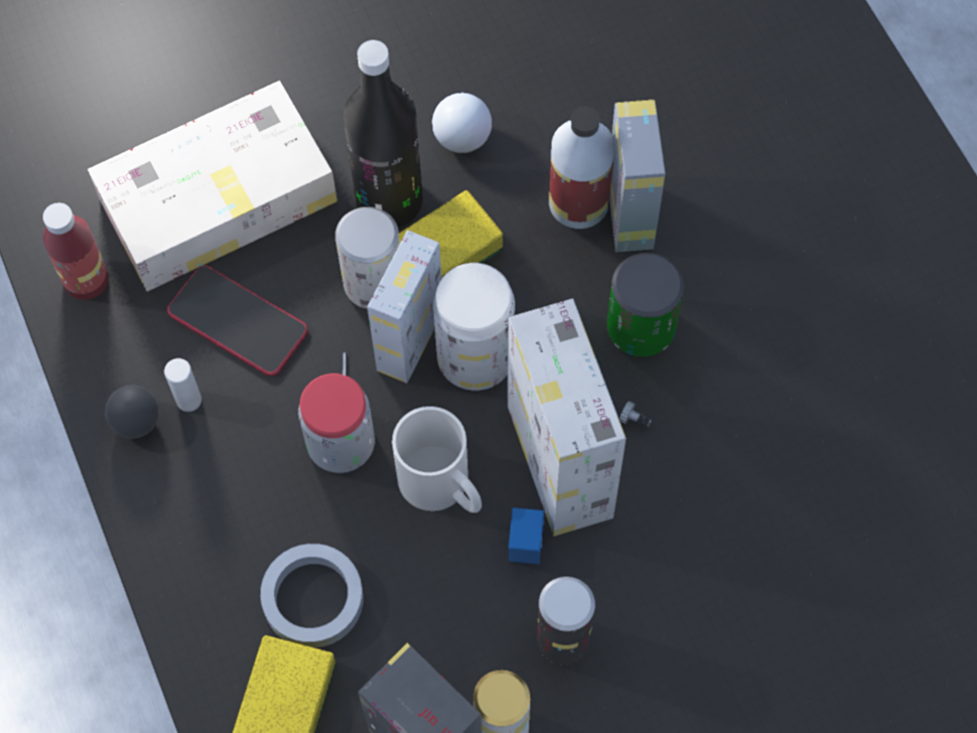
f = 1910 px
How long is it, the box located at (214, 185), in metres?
0.24
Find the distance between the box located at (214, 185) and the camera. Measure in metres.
2.1
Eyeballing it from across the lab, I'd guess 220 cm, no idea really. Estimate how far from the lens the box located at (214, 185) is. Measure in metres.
2.1
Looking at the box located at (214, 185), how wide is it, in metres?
0.15
